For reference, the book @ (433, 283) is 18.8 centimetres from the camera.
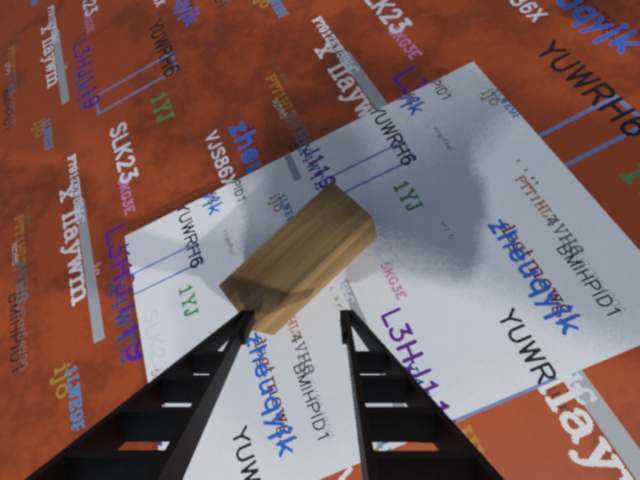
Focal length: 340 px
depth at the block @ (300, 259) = 17.7 centimetres
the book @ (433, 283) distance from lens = 18.8 centimetres
